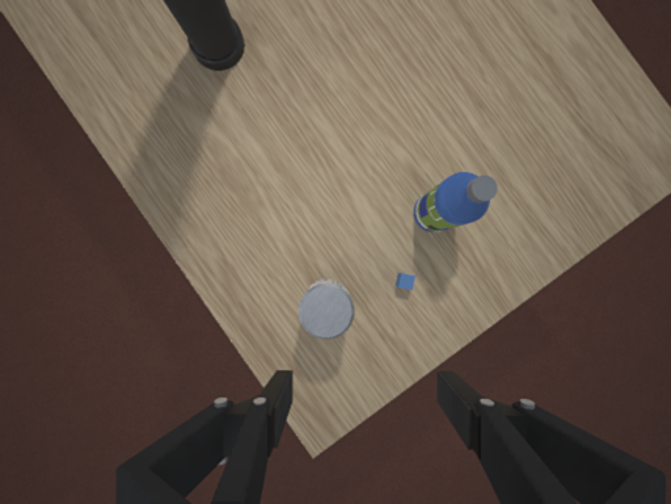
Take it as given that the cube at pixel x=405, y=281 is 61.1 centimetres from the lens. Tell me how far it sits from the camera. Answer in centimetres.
61.1 centimetres
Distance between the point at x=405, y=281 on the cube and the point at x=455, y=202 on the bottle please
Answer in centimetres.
approx. 20.5 centimetres
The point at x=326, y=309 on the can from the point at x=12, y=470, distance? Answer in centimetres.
approx. 258.3 centimetres
